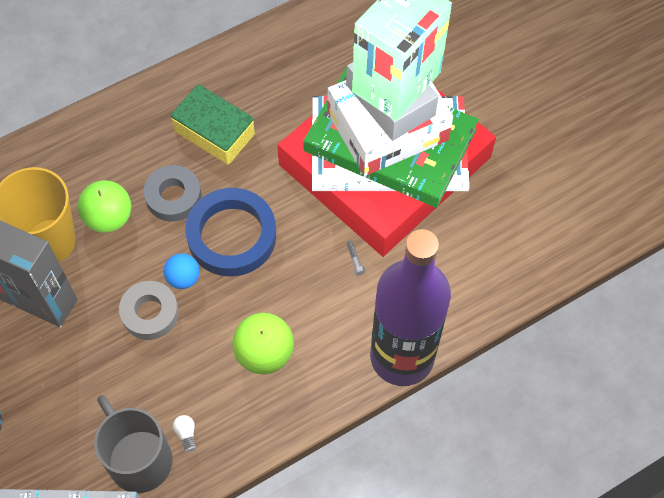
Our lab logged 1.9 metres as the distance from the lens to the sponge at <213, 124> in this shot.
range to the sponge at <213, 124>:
1.9 metres
